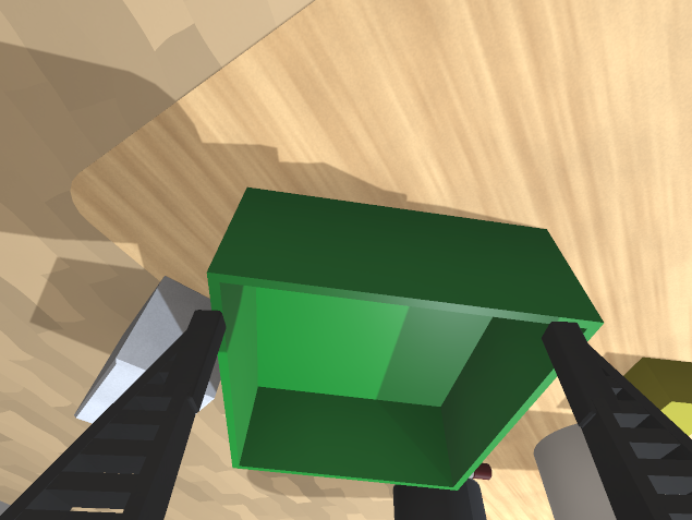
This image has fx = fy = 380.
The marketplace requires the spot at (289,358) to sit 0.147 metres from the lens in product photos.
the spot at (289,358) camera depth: 0.197 metres
